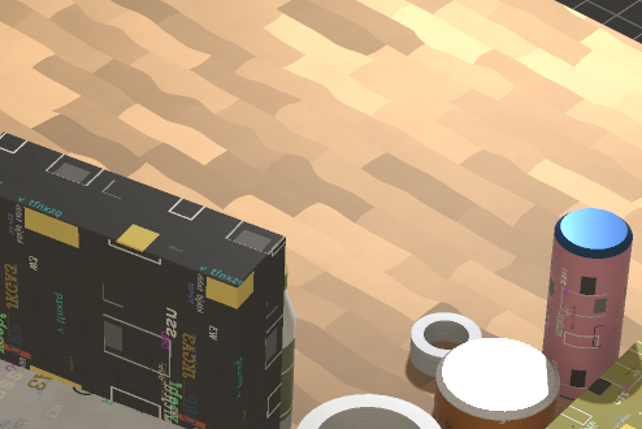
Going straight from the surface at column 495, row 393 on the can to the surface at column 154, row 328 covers 0.34 meters.
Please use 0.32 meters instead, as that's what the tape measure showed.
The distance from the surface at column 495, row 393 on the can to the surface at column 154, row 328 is 0.32 meters.
